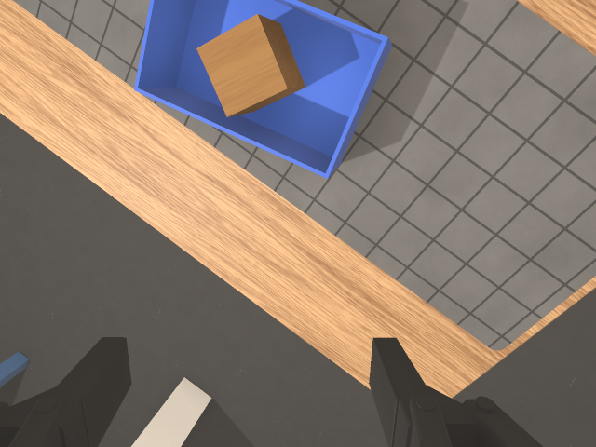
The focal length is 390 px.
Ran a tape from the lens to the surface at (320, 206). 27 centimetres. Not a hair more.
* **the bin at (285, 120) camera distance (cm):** 25
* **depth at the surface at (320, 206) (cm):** 27
